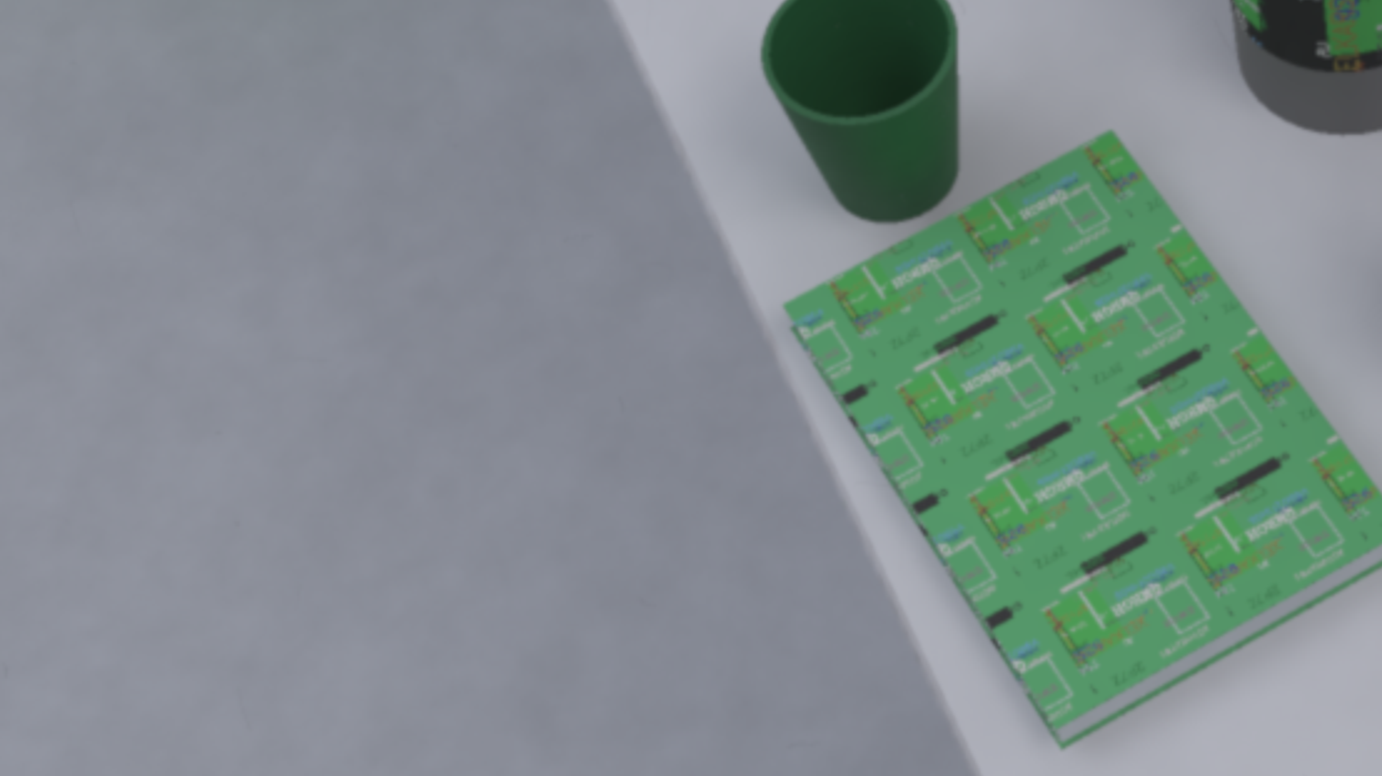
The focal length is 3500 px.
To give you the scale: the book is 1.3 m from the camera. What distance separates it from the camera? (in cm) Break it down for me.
Depth = 130.0 cm (your figure)
There's nothing to calculate: the depth is 130.0 cm.
